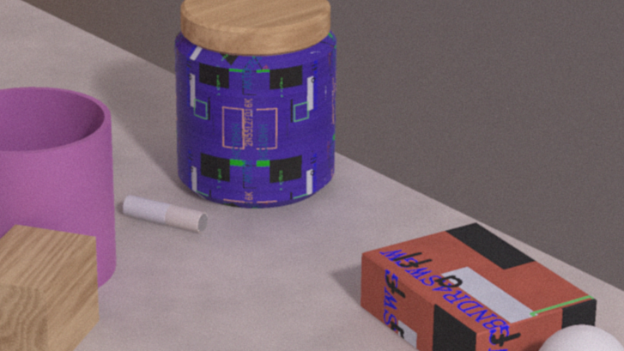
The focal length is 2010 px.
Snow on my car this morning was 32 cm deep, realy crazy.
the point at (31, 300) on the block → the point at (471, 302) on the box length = 19 cm
